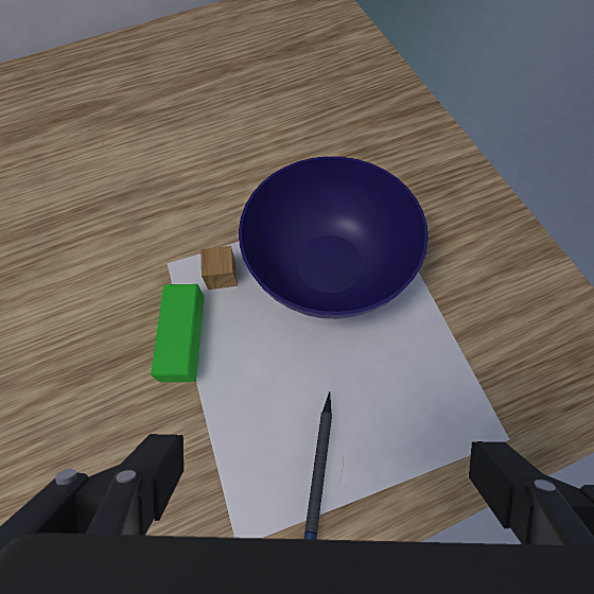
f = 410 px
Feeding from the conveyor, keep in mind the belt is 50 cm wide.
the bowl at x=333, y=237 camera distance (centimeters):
46
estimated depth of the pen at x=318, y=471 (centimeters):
35
